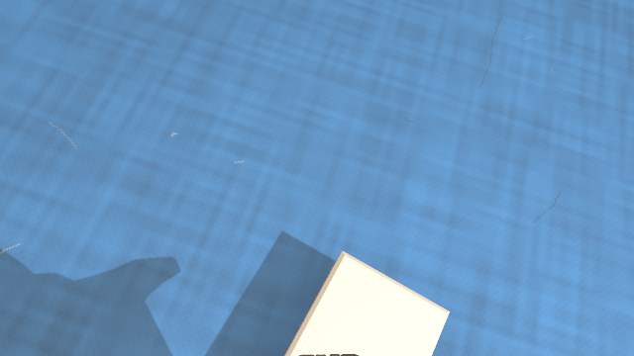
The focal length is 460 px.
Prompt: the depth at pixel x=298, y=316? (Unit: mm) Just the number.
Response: 163

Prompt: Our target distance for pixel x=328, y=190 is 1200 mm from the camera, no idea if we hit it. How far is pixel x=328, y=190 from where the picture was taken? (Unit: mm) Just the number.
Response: 184

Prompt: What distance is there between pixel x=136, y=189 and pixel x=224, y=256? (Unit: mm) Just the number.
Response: 43

